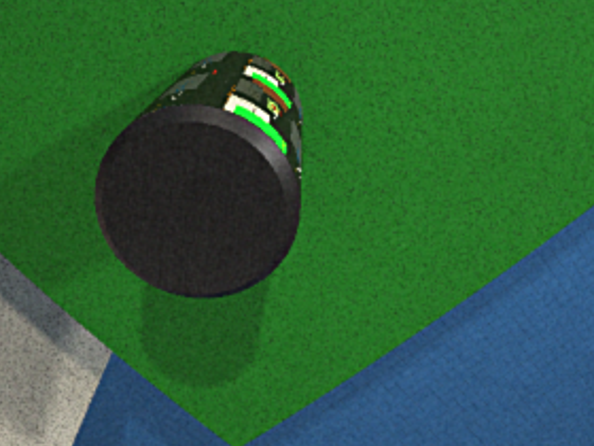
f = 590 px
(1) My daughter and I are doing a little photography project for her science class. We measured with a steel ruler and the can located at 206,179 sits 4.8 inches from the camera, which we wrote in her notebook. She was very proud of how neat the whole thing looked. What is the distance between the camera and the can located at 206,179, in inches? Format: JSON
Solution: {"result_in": 4.8}
